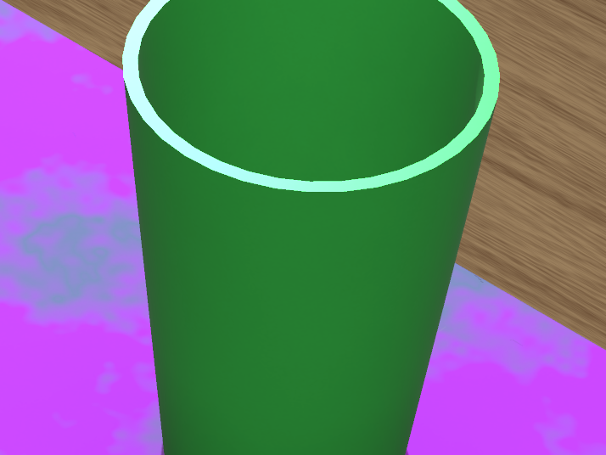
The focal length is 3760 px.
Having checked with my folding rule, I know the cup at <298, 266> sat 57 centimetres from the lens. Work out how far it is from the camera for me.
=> 57 centimetres
